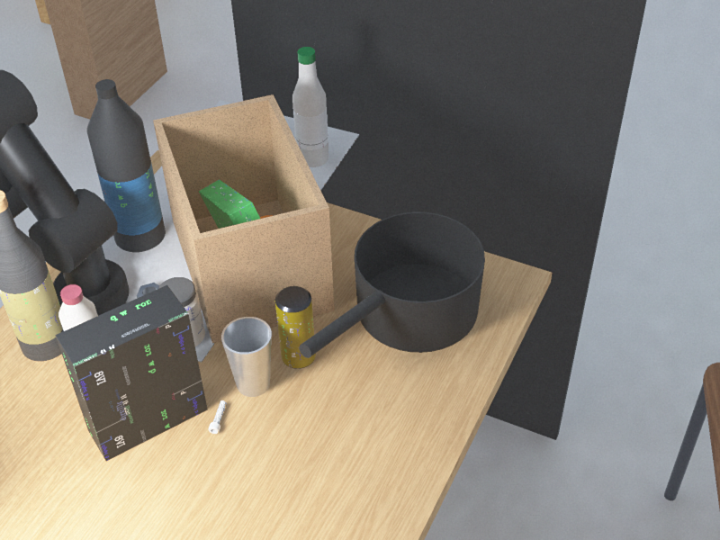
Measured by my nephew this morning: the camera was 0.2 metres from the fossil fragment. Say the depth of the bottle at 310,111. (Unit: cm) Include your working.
Physical size ≈ 5.7 cm
Endpoints: (294, 107), (326, 106)
Size in pixels = √((326 - 294)² + (107 - 106)²) = 32 px
Focal length ≈ 1020 px
Depth = focal length · physical size / size in pixels = 1020 · 5.7 / 32 = 181.7 cm
